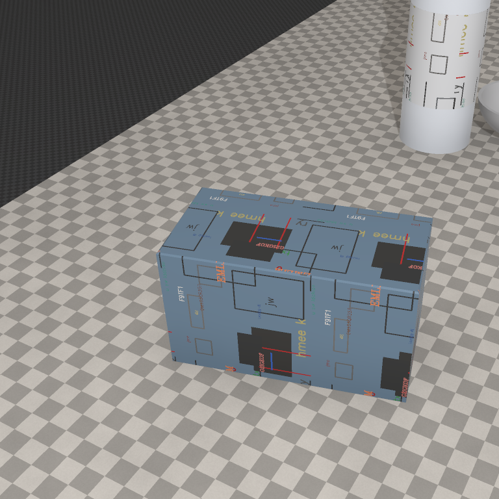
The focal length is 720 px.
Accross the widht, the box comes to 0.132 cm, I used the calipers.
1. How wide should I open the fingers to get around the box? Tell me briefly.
I think there's been a mix-up: it looks like 0.132 m, not 0.132 cm.
